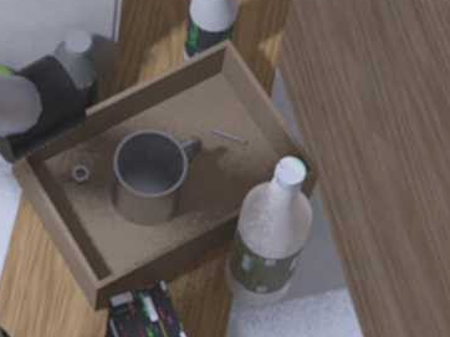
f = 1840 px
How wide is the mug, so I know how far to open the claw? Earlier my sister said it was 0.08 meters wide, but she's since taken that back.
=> The width of the mug is 0.09 meters.
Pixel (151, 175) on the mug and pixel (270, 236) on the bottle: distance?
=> The direct distance between pixel (151, 175) on the mug and pixel (270, 236) on the bottle works out to 0.27 meters.
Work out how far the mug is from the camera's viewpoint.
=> Measured from the camera, the mug is 2.22 meters away.
